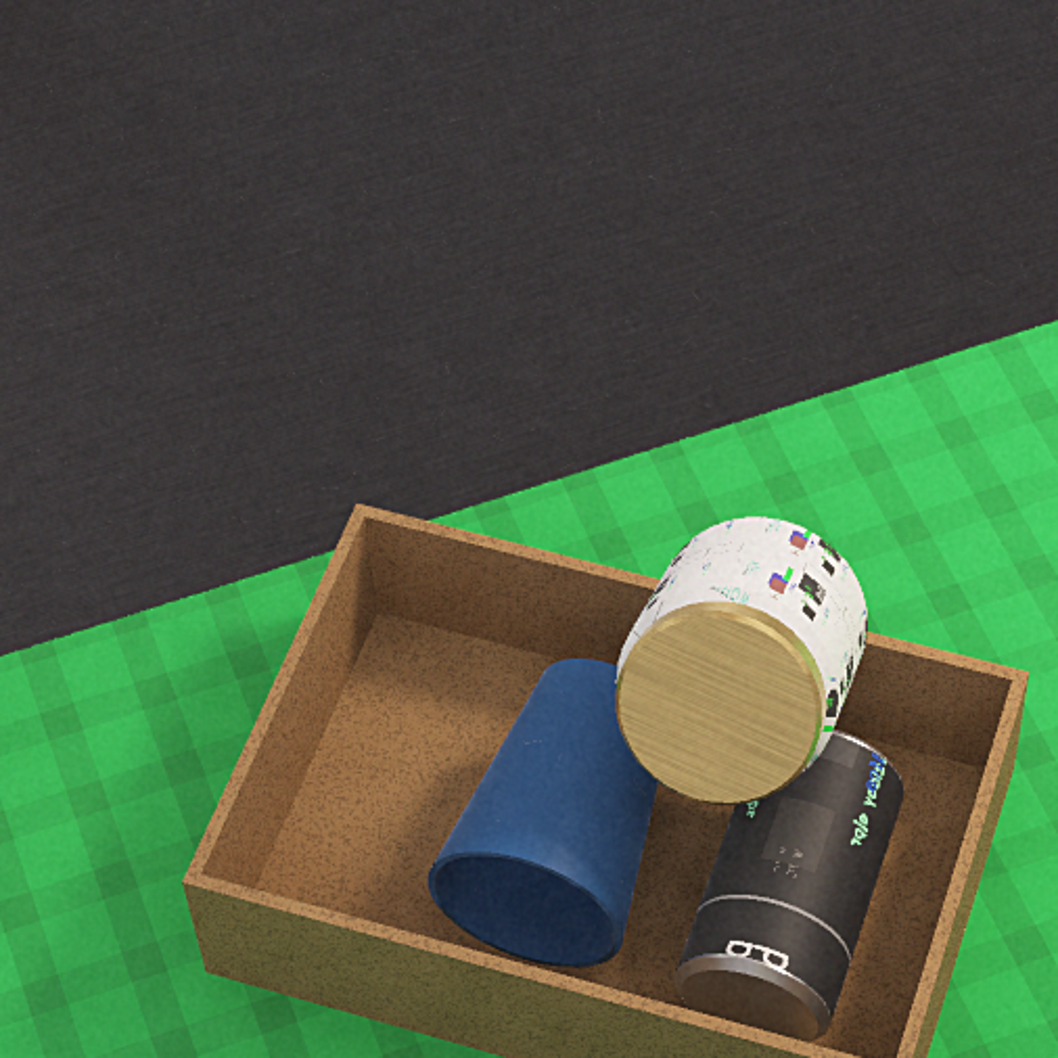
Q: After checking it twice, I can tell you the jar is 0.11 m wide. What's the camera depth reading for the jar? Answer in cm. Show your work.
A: Actual size ≈ 11.0 cm (as stated)
Edges: (642, 612), (839, 710)
Size in the image = √((839 - 642)² + (710 - 612)²) = 220 px
Focal length ≈ 3170 px
Depth = focal length × actual size / size in the image = 3170 × 11.0 / 220 = 158.5 cm
